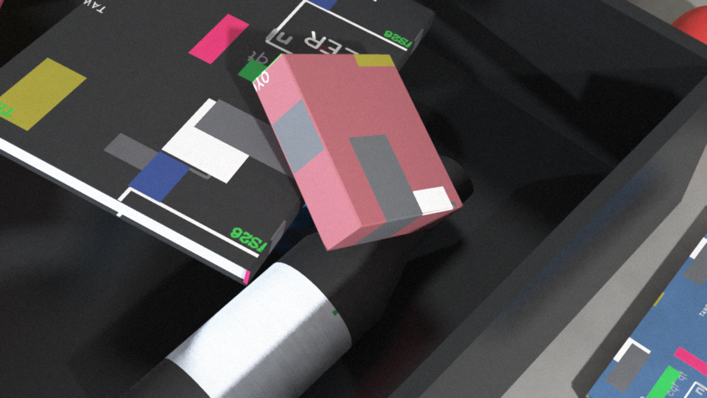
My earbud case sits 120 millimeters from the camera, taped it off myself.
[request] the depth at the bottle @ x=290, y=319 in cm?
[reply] approx. 45.5 centimeters
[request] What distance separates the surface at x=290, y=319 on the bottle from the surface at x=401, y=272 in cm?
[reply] approx. 7.5 centimeters
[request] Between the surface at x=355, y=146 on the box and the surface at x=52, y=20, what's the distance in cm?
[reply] approx. 33.1 centimeters
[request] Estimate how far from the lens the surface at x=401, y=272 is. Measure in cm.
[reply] approx. 50 centimeters
